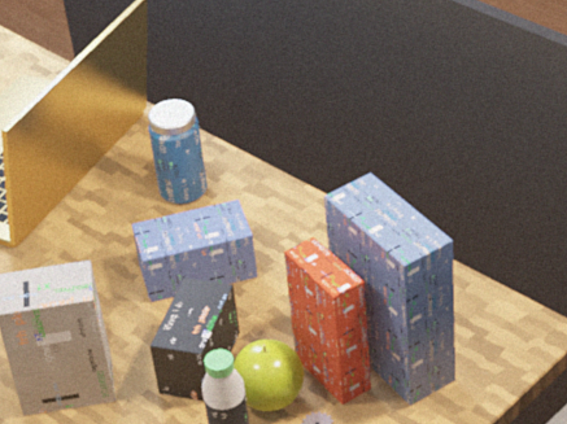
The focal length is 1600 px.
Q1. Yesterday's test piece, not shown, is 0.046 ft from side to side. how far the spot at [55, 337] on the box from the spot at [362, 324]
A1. 1.1 ft

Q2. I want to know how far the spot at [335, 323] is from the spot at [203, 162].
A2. 1.4 ft

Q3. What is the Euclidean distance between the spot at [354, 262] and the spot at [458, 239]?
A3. 2.3 ft

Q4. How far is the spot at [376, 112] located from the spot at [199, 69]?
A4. 1.3 ft

